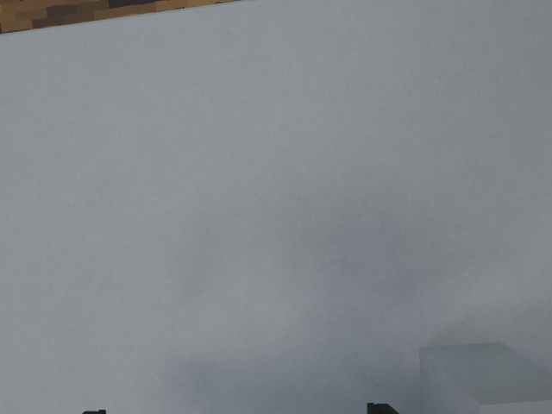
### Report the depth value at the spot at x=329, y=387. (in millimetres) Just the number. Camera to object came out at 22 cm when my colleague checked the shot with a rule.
220

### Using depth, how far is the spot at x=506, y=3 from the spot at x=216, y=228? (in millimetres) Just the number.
182

